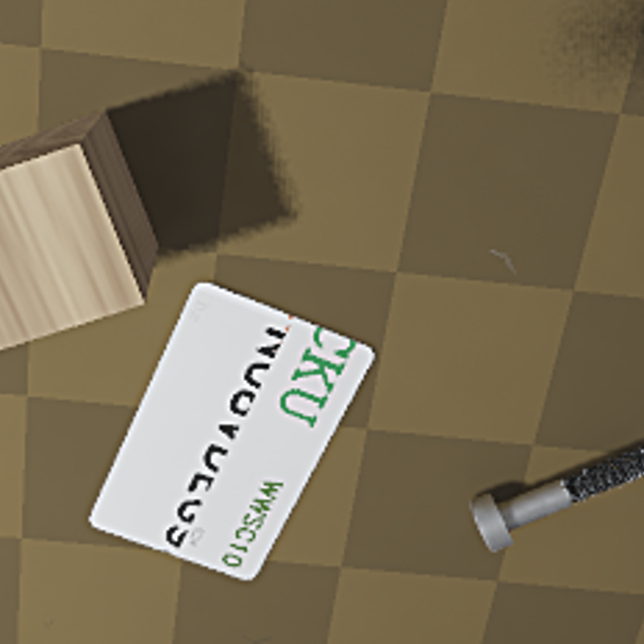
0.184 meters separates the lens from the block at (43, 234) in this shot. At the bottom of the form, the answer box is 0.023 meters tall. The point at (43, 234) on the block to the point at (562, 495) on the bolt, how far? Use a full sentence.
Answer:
Measured point to point, the point at (43, 234) on the block and the point at (562, 495) on the bolt are 0.17 meters apart.
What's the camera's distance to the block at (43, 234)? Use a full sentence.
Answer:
Seen from the camera, the block at (43, 234) lies at a depth of 0.184 meters.
